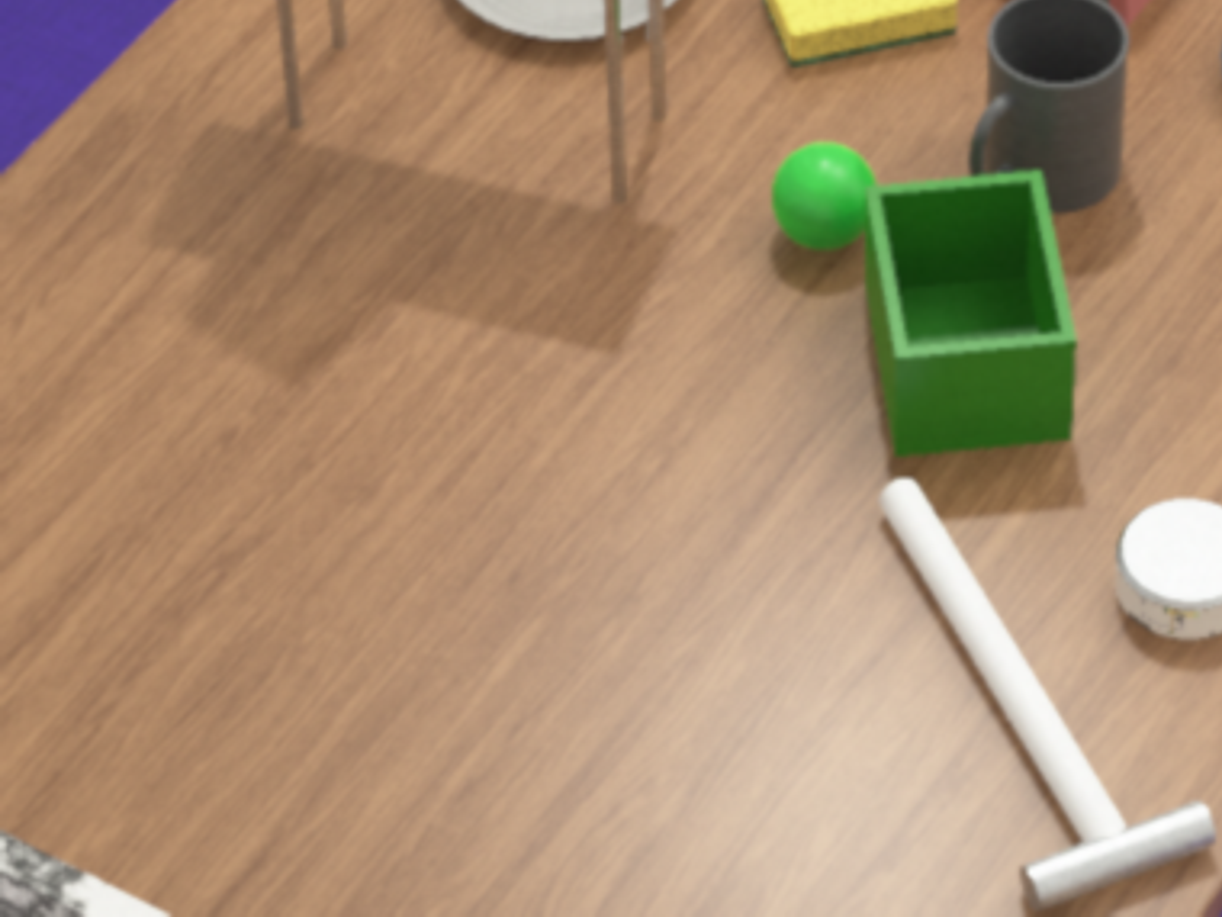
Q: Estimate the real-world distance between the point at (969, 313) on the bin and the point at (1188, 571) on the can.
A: 0.9 feet
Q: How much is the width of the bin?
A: 0.4 feet
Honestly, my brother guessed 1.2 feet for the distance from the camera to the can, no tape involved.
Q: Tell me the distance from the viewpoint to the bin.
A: 11.4 feet
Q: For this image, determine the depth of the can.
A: 10.8 feet
